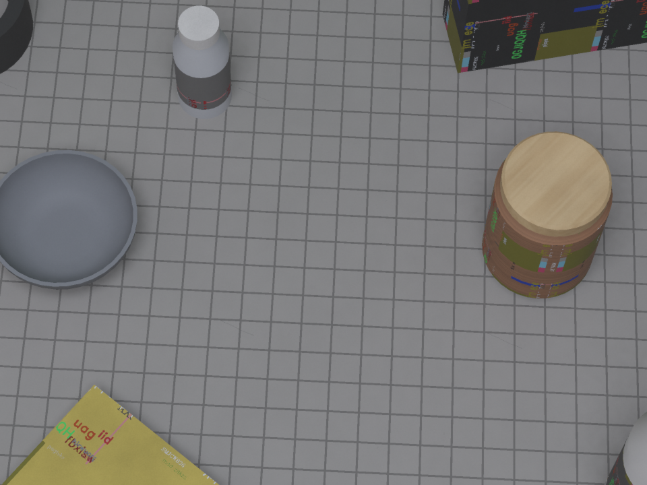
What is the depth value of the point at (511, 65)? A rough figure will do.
1.5 meters.
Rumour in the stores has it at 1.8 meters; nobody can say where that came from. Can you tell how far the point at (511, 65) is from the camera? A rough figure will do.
1.5 meters.
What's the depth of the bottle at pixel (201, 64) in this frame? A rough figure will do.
1.4 meters.
